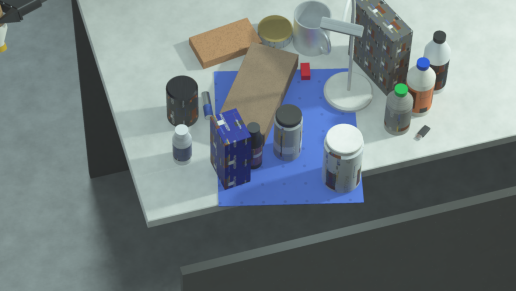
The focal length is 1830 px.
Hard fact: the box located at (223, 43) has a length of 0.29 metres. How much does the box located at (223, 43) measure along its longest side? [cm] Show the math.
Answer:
Real size = 29.0 cm (from the question)
So the length is 29.0 cm.
